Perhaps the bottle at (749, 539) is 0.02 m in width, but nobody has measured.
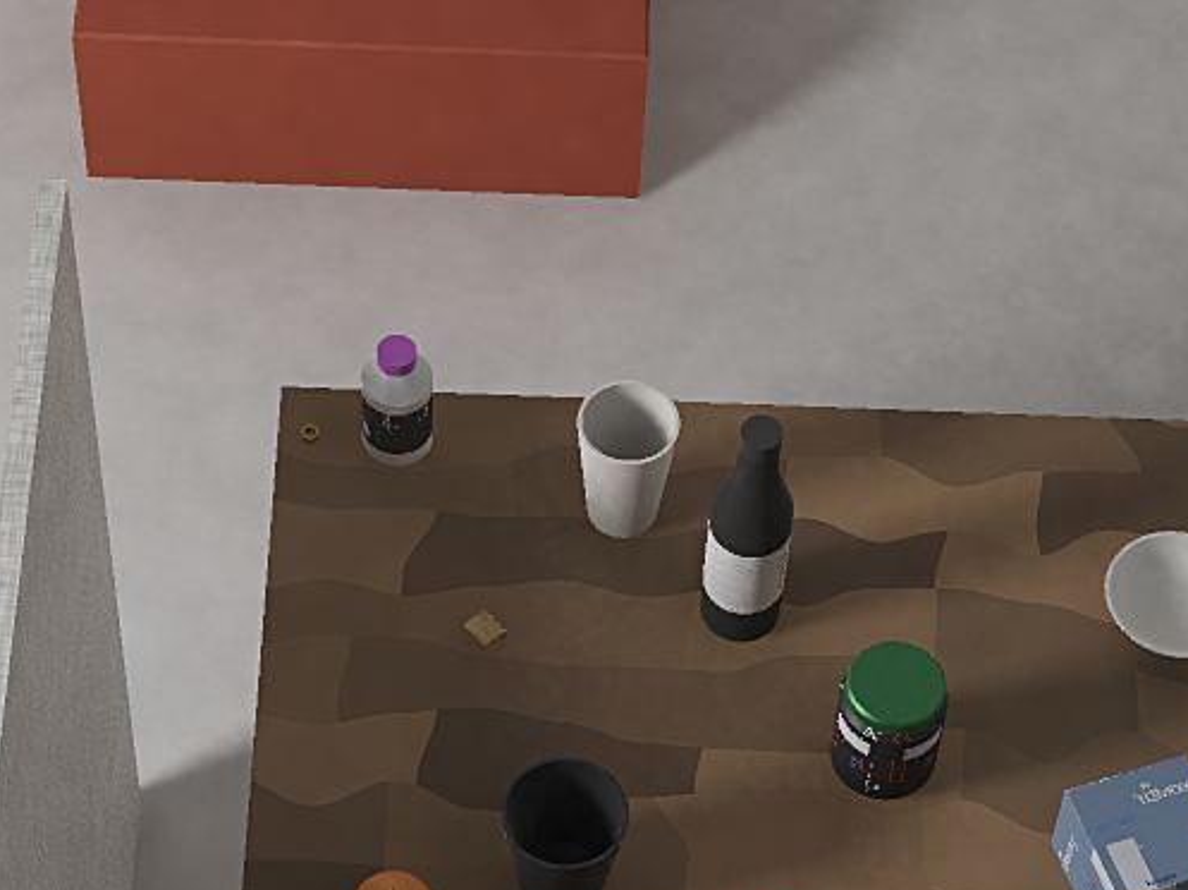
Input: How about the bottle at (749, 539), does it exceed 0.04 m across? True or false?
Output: true
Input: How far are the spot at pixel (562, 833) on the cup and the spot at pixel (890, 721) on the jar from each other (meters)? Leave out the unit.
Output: 0.25
